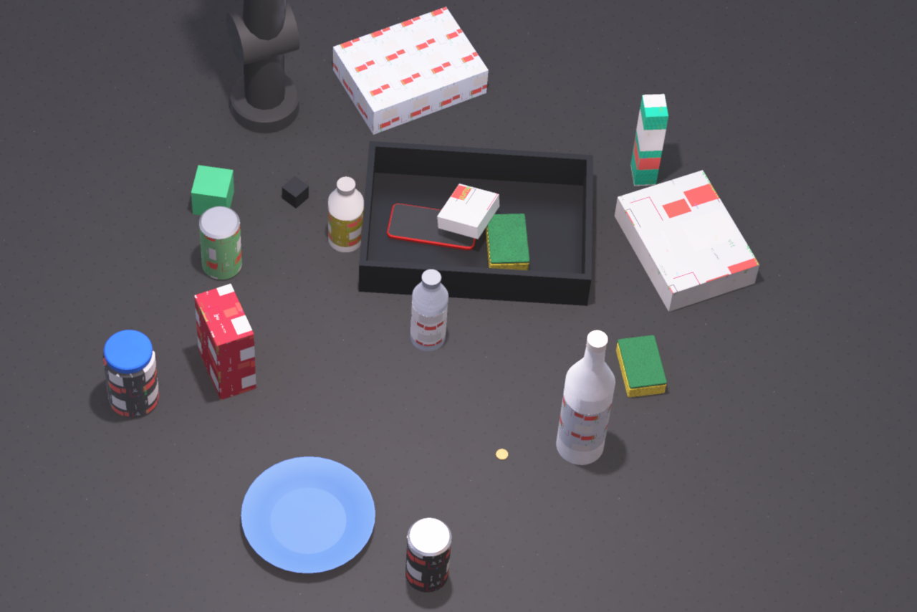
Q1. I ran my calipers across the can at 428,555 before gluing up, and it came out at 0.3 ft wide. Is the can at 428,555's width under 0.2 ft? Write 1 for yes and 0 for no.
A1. 0

